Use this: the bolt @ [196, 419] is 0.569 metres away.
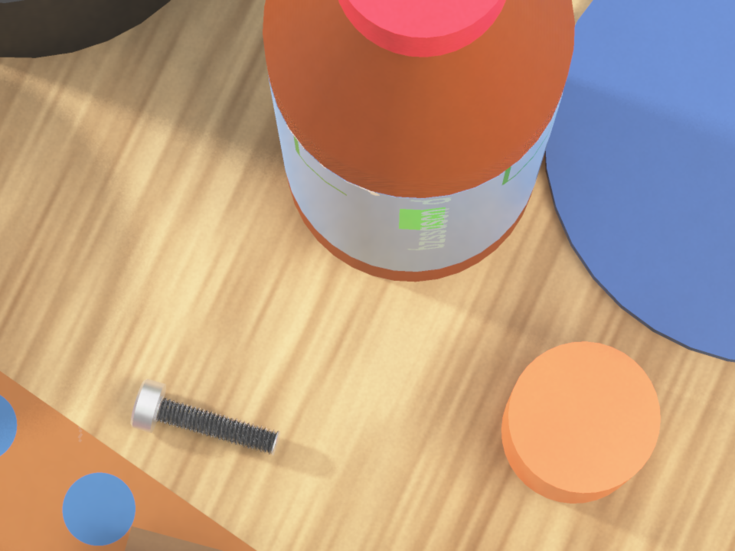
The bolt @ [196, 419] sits 0.569 metres from the camera.
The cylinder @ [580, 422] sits 0.545 metres from the camera.
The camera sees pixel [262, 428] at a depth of 0.571 metres.
